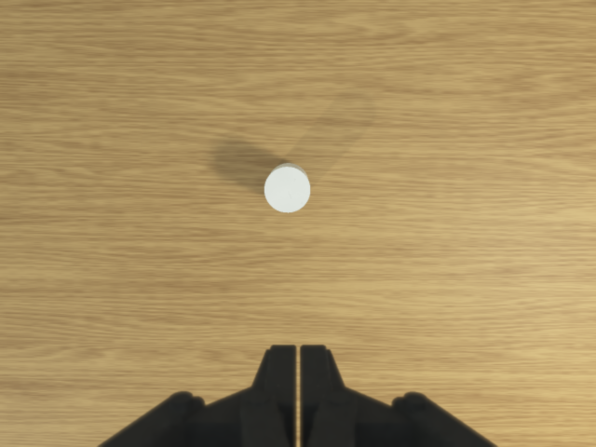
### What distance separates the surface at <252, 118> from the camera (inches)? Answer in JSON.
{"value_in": 13.9}

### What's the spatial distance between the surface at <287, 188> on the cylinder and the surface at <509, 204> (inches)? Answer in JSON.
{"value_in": 7.1}

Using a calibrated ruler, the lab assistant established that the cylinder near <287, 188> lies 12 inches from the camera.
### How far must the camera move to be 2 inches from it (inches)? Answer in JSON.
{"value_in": 10}

